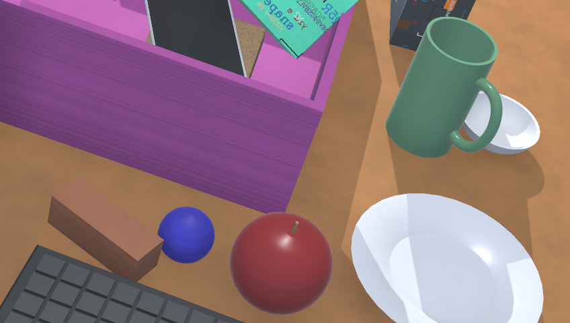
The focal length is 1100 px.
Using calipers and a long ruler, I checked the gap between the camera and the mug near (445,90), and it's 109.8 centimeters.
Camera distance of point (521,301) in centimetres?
Roughly 102.7 centimeters.
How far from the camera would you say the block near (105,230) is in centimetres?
Roughly 93 centimeters.
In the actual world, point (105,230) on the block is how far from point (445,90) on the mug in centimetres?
Roughly 37.7 centimeters.
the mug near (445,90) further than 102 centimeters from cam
Yes.
